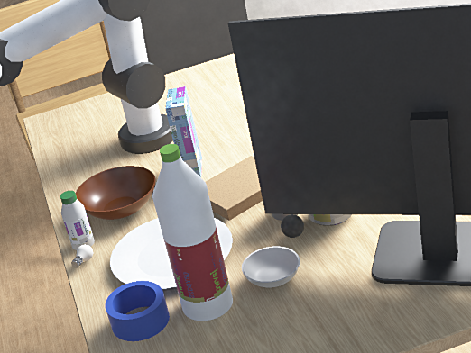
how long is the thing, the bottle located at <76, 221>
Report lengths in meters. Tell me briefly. About 0.11 meters.
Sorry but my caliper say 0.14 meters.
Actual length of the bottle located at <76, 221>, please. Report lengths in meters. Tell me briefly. No need to estimate: it's 0.14 meters.
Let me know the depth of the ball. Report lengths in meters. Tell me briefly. The camera is 2.05 meters from the ball.
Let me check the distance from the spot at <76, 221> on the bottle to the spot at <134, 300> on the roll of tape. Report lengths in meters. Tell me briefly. 0.3 meters
